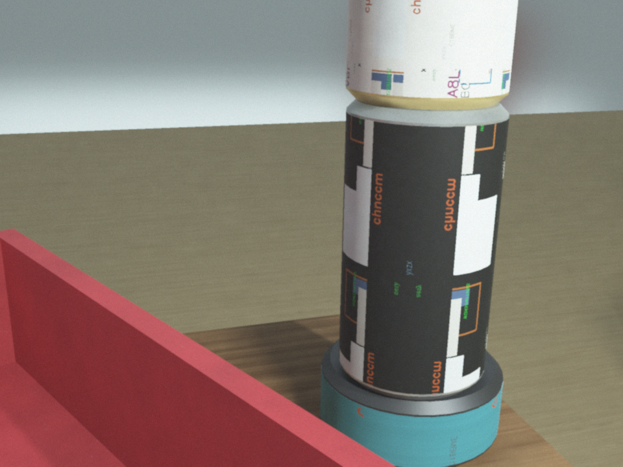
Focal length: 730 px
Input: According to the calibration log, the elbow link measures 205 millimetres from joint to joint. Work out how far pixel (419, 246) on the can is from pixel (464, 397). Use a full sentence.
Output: Pixel (419, 246) on the can and pixel (464, 397) are 75 millimetres apart.
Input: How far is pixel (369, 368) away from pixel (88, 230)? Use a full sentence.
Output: Between pixel (369, 368) and pixel (88, 230), the distance is 2457 millimetres.
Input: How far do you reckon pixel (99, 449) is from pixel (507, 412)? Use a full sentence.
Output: Taking depth into account, pixel (99, 449) and pixel (507, 412) are 197 millimetres apart.
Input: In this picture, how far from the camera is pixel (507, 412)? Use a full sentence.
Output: Relative to the camera, pixel (507, 412) sits at a depth of 365 millimetres.
